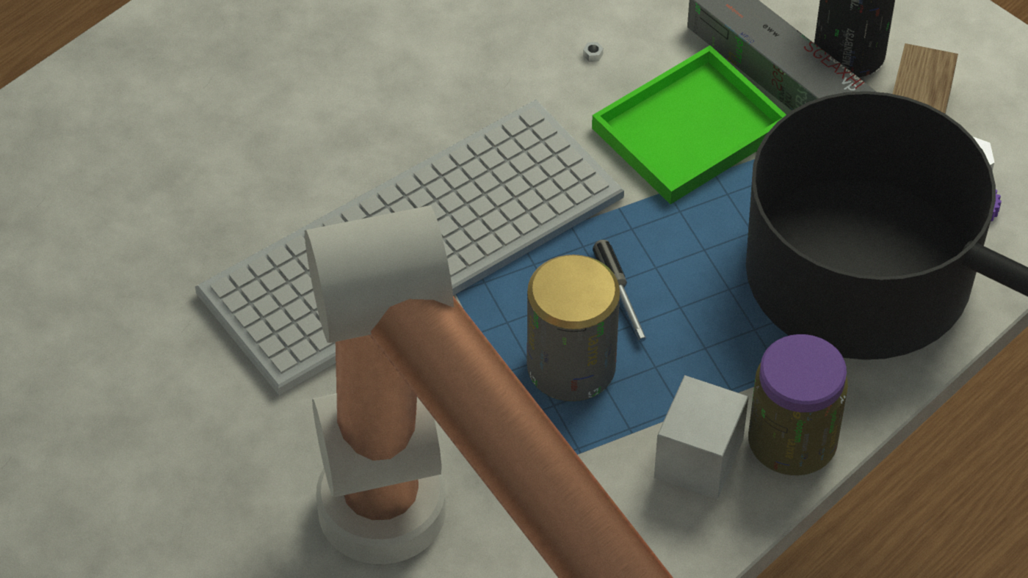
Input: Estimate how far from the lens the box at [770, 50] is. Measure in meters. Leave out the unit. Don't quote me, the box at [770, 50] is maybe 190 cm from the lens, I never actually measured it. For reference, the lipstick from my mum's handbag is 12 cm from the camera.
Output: 2.34
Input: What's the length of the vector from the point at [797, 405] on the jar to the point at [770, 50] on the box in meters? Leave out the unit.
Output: 0.43
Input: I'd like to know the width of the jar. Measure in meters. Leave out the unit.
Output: 0.07
